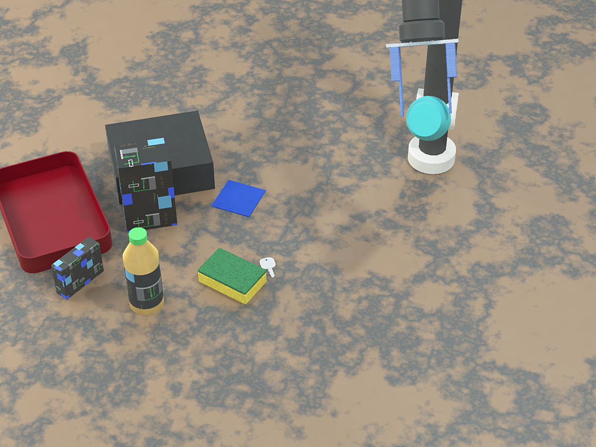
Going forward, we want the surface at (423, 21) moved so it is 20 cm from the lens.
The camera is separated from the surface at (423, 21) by 189 cm.
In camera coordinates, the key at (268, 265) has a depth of 220 cm.
